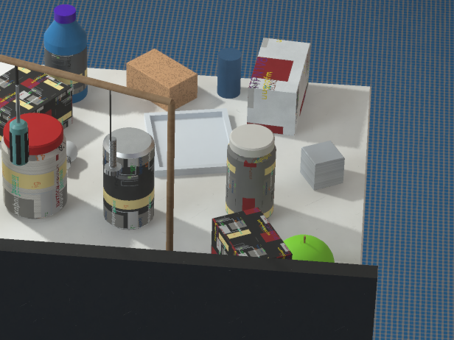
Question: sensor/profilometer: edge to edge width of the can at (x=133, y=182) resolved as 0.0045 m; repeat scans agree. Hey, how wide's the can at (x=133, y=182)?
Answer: That 0.0045 m doesn't fit this picture. I'd estimate 0.07 m.

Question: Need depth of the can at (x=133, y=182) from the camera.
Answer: The depth is 2.91 m.

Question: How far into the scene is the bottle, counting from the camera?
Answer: Roughly 3.13 m.

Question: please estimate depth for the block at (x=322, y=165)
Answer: It's roughly 3.01 m from the lens.

